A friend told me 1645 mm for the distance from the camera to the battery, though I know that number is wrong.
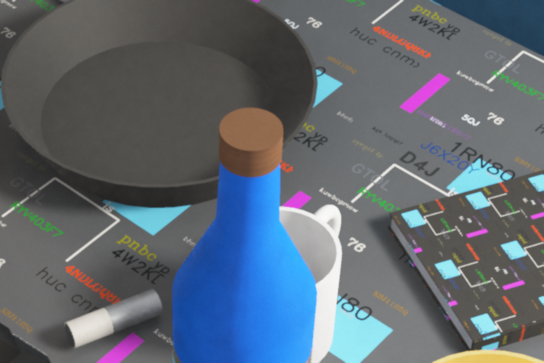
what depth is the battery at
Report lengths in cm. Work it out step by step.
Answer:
True span ≈ 1.8 cm
Edges: (108, 305), (118, 331)
Apparent span = sqrt((118 - 108)^2 + (331 - 305)^2) = 28 px
Focal length ≈ 1440 px
Distance from the camera = focal length * true span / apparent span = 1440 * 1.8 / 28 = 92.6 cm
